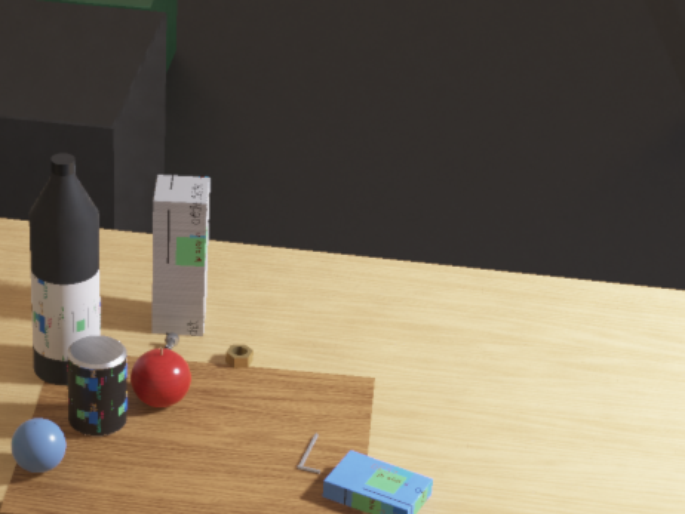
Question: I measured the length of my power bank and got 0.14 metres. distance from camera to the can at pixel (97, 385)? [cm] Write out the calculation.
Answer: True size ≈ 12.7 cm
Edge pixels: (97, 335), (97, 436)
Size in the image = 436 - 335 = 101 px
Focal length ≈ 1950 px
Depth = focal length × true size / size in the image = 1950 × 12.7 / 101 = 245.2 cm
